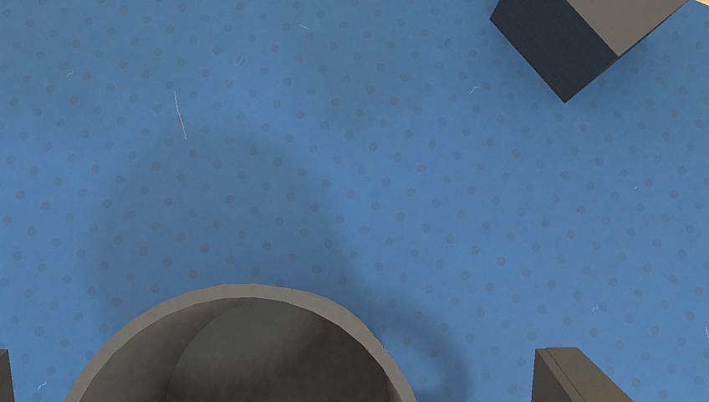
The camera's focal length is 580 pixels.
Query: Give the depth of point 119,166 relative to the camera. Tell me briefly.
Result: Maybe 21.5 cm.
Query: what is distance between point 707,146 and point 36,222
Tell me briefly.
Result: Around 25.1 cm, point to point.
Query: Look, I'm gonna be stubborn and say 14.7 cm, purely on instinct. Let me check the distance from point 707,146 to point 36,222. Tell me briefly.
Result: roughly 25.1 cm
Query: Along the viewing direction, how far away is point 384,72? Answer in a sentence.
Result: I'd say 22.3 cm.
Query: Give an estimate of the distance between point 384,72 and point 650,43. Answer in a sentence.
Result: I'd say 10.5 cm.
